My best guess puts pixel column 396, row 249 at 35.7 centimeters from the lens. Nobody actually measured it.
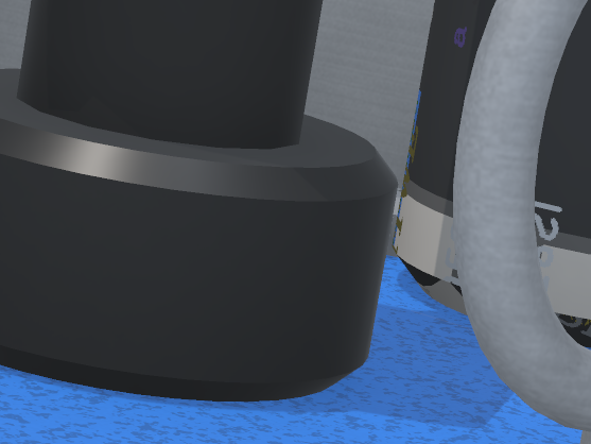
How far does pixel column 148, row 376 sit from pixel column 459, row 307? ~10.7 centimeters
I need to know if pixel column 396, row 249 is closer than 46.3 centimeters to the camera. nope
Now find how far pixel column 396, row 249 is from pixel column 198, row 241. I get 11.6 centimeters.
